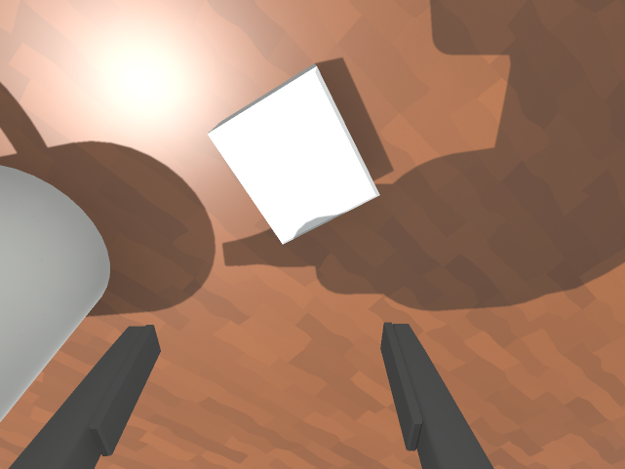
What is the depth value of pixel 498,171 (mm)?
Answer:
Its depth is about 128mm.
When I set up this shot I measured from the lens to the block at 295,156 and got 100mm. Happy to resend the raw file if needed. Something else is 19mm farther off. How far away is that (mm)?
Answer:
That would be 119mm.
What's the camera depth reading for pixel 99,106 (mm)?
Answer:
The camera is 113mm from pixel 99,106.
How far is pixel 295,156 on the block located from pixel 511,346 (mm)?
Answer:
I get 137mm.
